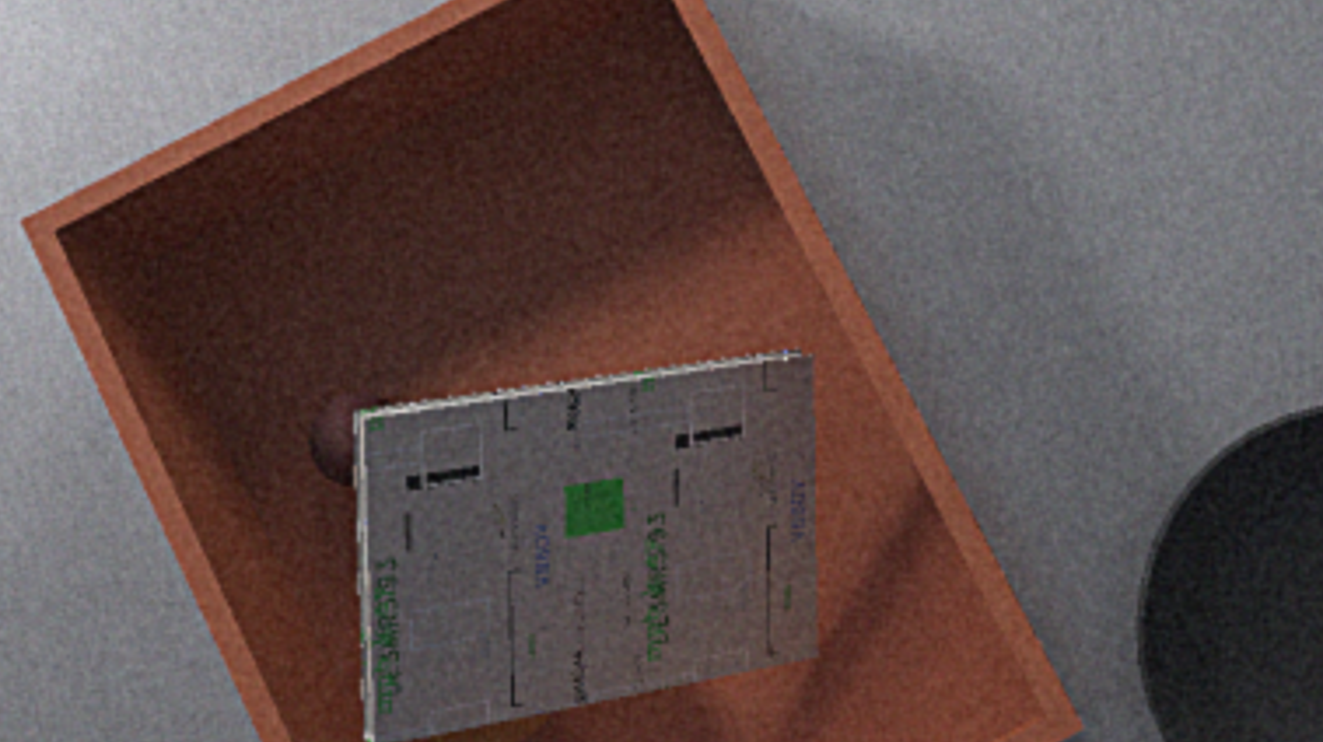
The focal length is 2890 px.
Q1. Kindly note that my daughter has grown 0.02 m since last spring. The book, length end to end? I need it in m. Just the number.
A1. 0.2

